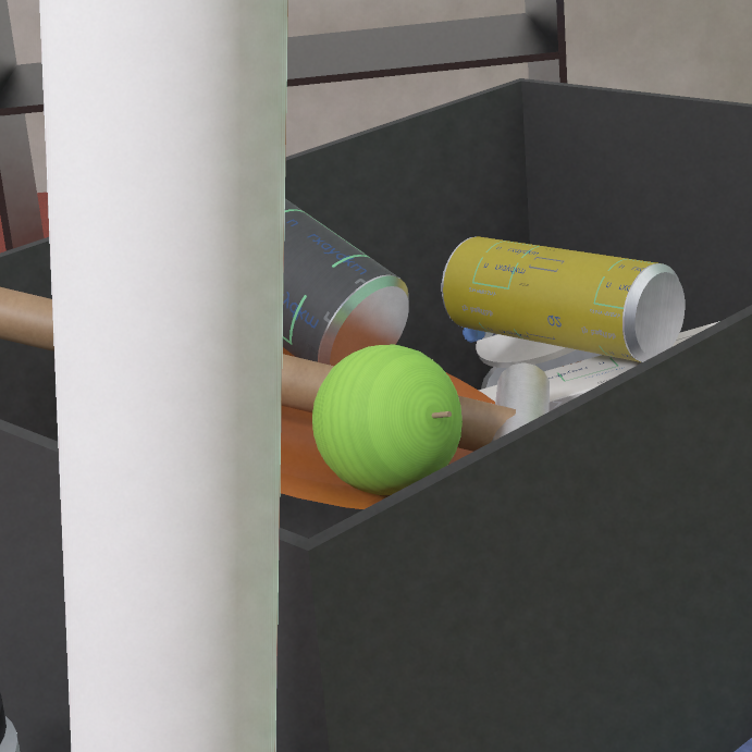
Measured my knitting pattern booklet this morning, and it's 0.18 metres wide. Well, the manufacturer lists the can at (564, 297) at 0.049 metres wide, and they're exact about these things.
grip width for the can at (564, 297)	0.049 metres
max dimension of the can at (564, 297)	0.131 metres
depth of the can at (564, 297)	0.892 metres
